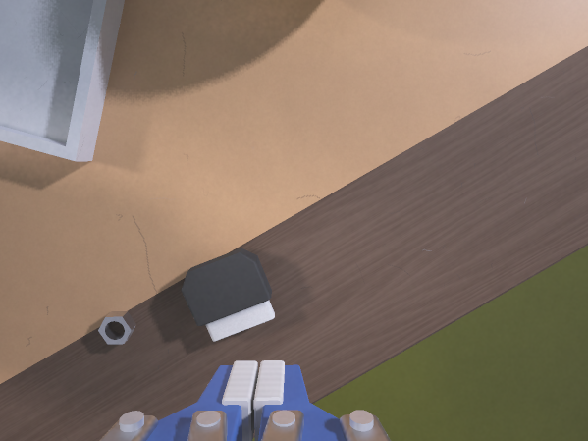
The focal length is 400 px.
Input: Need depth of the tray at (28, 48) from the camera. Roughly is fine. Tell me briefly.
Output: It's roughly 6 inches from the lens.
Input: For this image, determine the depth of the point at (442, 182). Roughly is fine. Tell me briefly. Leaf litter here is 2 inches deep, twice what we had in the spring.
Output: 7 inches from the camera.
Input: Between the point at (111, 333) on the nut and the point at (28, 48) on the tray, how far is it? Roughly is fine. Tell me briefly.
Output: Roughly 5 inches.
